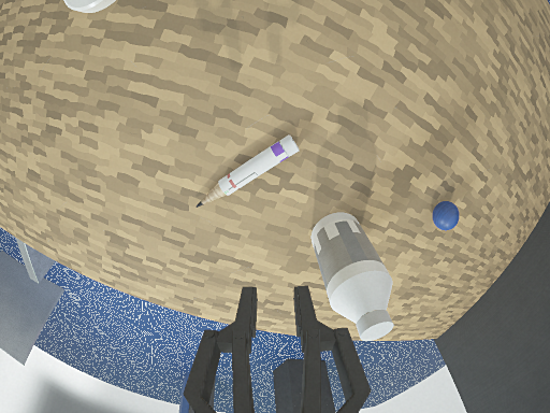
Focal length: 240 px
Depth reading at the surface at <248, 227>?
275 millimetres
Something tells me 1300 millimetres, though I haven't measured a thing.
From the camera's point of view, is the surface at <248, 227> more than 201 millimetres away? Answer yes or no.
Yes
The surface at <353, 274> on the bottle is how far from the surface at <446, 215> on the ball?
168 millimetres
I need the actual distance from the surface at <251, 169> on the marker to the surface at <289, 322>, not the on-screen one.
286 millimetres
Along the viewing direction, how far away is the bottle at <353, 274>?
190 millimetres
